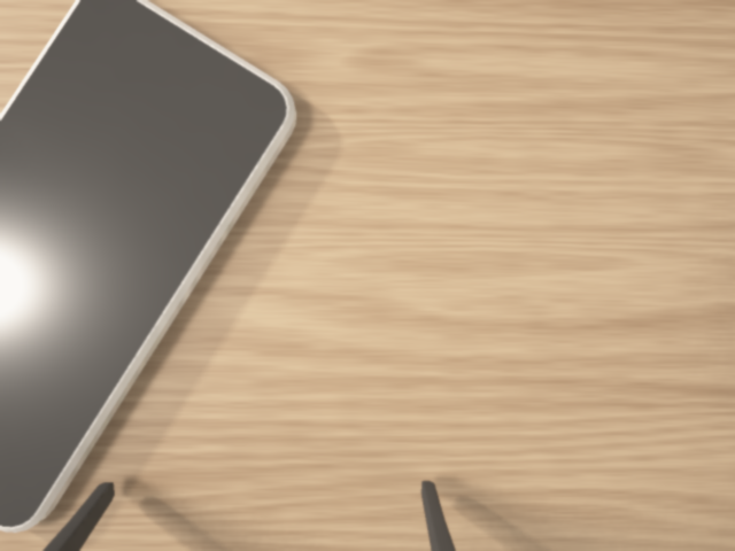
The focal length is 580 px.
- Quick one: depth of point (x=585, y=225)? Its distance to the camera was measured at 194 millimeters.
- 194 millimeters
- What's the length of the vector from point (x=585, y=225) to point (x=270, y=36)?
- 122 millimeters
